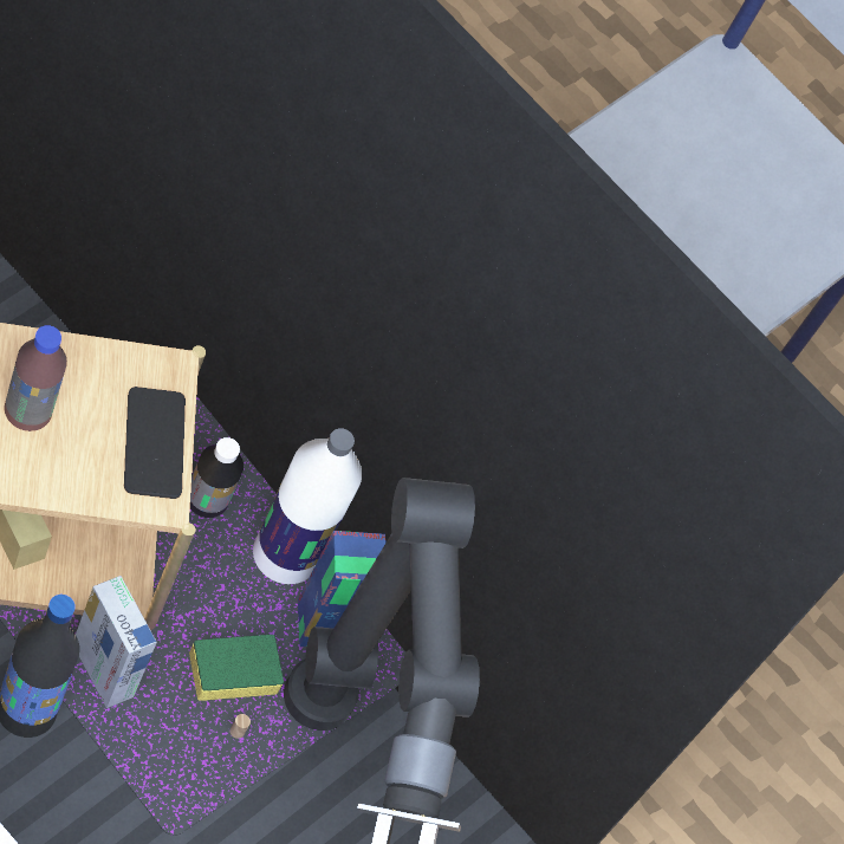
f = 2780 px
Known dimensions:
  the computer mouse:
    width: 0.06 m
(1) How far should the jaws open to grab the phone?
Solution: 0.07 m.
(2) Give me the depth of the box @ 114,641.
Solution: 3.35 m.
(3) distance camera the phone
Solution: 3.33 m.
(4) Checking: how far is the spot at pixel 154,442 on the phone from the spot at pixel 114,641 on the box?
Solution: 0.24 m.
